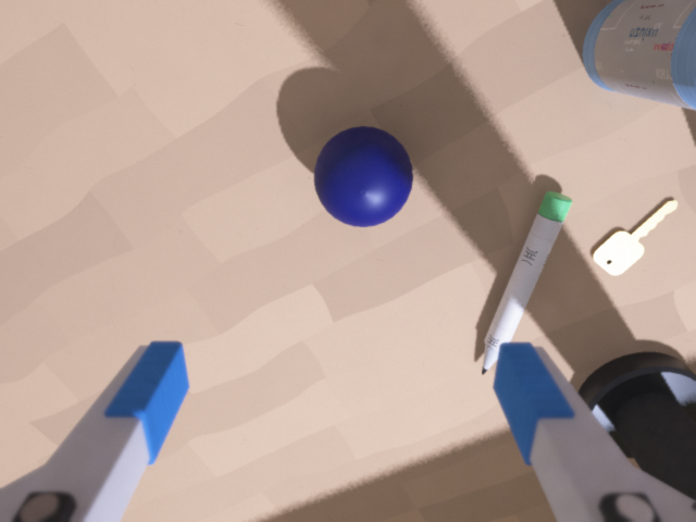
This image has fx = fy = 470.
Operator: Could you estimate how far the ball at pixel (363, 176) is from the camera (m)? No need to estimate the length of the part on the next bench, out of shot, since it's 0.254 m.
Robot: 0.244
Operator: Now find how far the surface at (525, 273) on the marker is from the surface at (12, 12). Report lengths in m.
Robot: 0.341
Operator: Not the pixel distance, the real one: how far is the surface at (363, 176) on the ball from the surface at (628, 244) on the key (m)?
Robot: 0.192
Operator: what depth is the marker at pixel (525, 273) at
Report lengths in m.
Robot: 0.31
